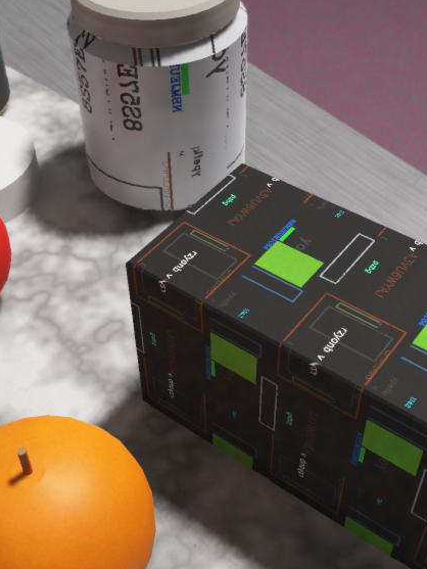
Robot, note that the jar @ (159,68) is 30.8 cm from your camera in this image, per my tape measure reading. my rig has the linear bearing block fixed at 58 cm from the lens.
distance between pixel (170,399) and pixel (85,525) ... 7.9 cm.
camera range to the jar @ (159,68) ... 30.8 cm.
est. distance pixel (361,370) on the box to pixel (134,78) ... 15.5 cm.
